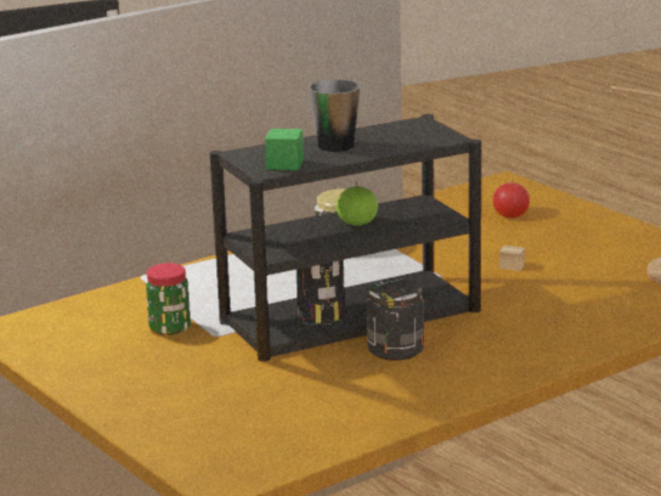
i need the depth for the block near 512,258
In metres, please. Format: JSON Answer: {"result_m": 2.84}
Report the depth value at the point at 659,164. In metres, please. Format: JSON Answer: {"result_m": 5.73}
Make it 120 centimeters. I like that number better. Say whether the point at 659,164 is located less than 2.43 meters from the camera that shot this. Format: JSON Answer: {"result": false}
